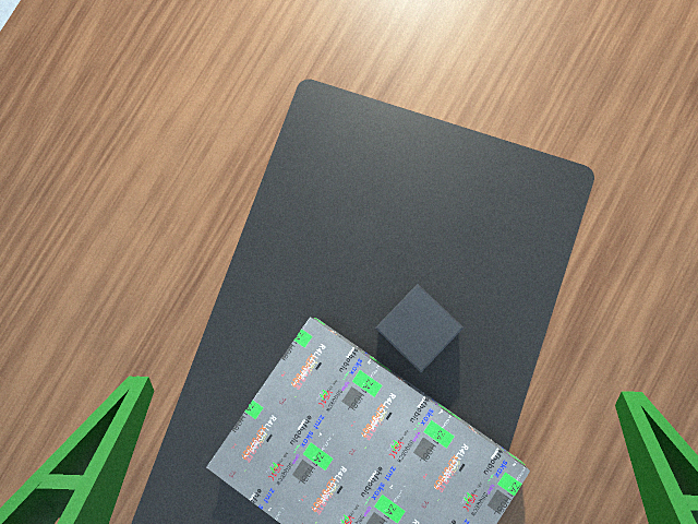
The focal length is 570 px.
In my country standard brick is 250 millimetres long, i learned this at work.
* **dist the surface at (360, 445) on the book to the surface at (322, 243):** 149 millimetres.
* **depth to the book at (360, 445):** 380 millimetres.
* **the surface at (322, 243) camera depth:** 432 millimetres.
